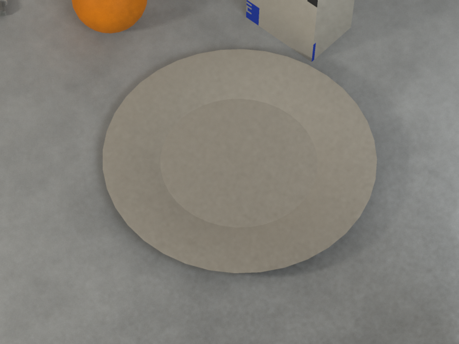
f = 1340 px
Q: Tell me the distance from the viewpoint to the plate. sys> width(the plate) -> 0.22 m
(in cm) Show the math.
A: True size: about 22.0 cm (your figure)
Opposite edges: (102, 161), (376, 161)
Size in pixels = 376 - 102 = 274 px
Distance from the camera = focal length * true size / size in pixels = 1340 * 22.0 / 274 = 107.6 cm
